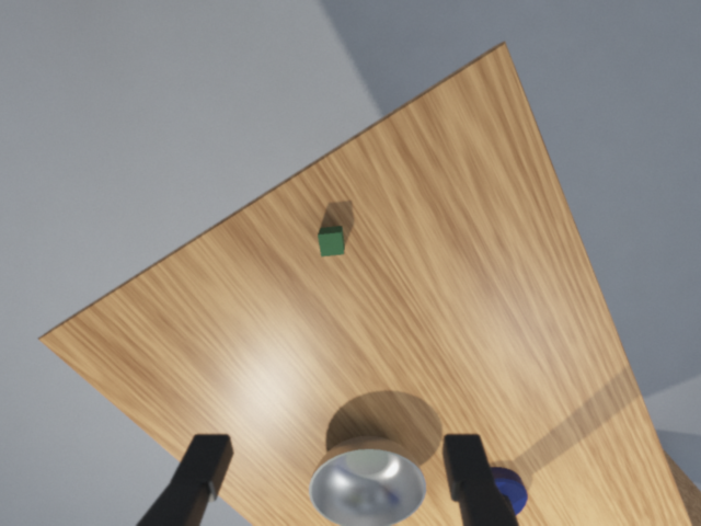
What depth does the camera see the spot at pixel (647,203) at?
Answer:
1269 millimeters
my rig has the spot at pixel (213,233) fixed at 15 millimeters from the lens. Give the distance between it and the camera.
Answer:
About 368 millimeters, going by the photo. Is 15 millimeters a typo?
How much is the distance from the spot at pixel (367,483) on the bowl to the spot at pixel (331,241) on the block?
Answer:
353 millimeters
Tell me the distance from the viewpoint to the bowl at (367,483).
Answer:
493 millimeters
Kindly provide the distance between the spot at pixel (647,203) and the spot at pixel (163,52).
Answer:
1705 millimeters
